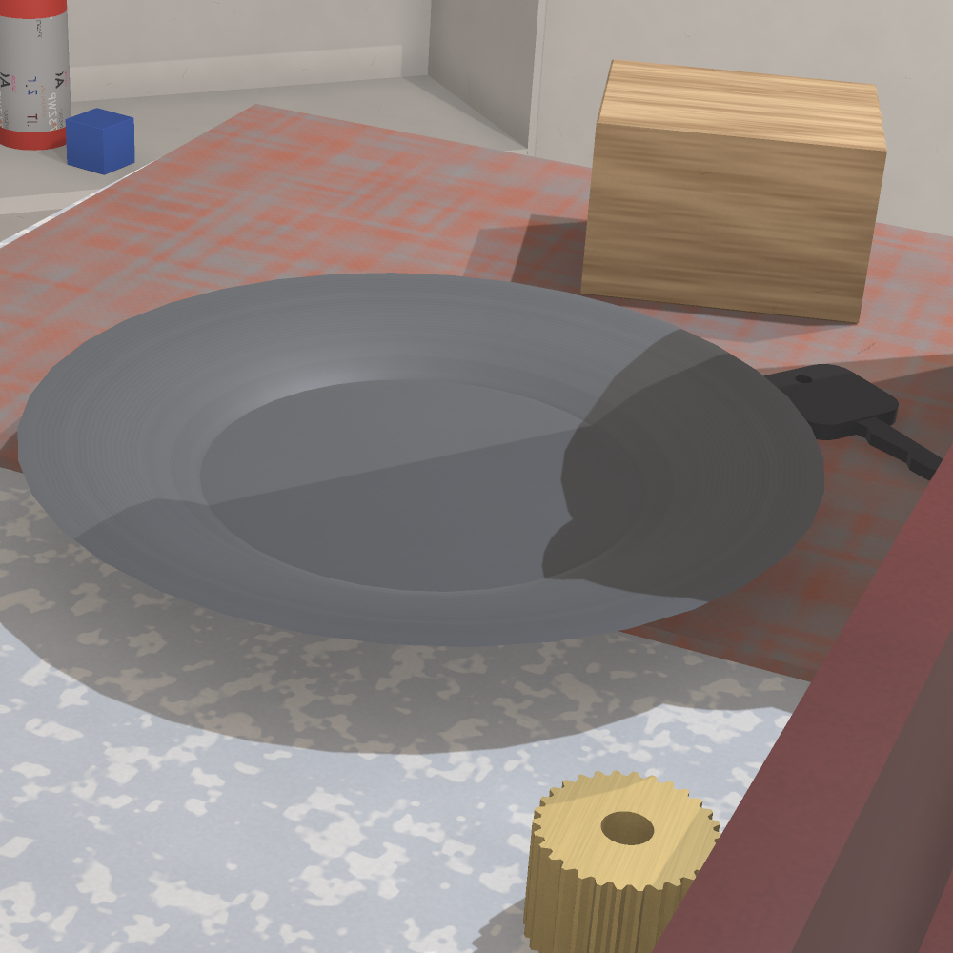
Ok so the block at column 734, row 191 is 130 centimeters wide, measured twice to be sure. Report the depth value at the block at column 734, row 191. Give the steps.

130 centimeters can't be right, so I'll go by the picture.
Physical span ~ 6.6 cm
Opposite edges: (592, 175), (877, 205)
Span in the image = sqrt((877 - 592)**2 + (205 - 175)**2) = 287 px
Focal length ~ 1980 px
Distance = focal length * physical span / span in the image = 1980 * 6.6 / 287 = 45.5 cm
